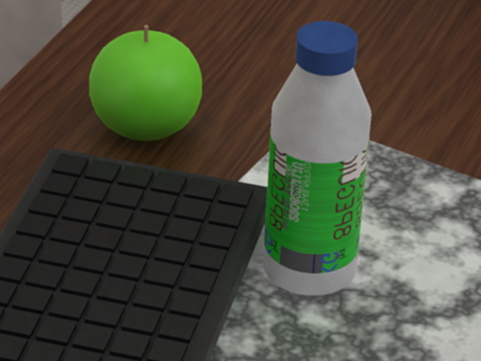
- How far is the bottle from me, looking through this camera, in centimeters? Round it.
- Its depth is about 90 cm.
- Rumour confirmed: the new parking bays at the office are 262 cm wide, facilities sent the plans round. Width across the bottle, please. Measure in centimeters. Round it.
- Approximately 5 cm.
